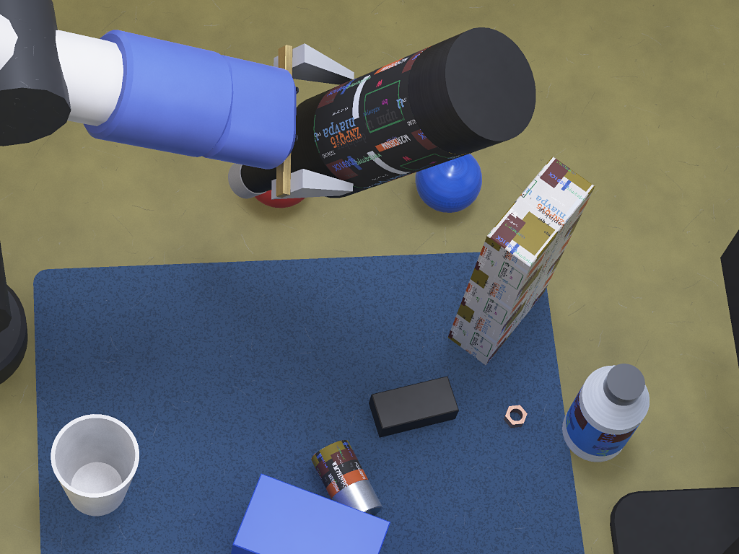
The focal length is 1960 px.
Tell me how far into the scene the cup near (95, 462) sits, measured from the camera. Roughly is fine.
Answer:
1.5 m
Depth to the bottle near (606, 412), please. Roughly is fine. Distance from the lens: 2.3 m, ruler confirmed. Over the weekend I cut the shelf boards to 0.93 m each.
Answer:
2.3 m
